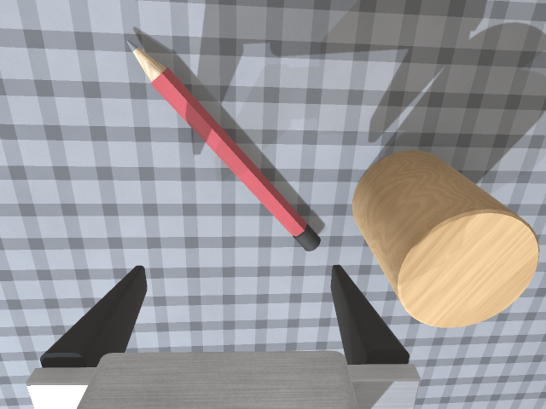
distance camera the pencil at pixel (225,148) 18.6 centimetres
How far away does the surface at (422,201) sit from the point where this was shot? 16.1 centimetres
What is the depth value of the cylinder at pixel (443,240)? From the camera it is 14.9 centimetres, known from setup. 14.9 centimetres
